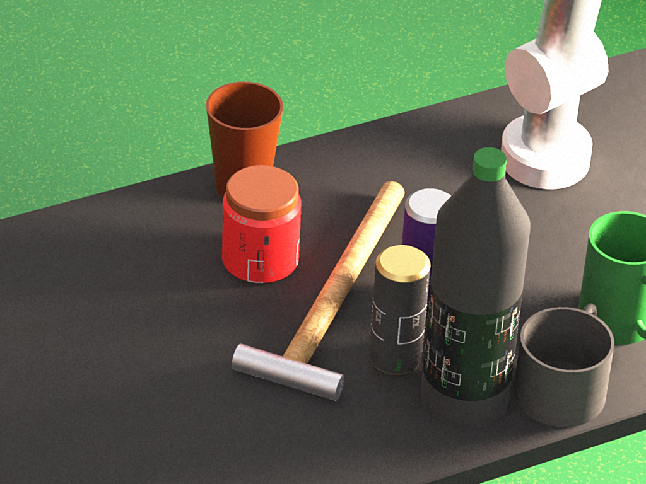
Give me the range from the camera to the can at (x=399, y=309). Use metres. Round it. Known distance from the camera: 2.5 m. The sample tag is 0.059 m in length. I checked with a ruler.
2.5 m.

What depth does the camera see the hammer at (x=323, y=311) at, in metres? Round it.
2.6 m.

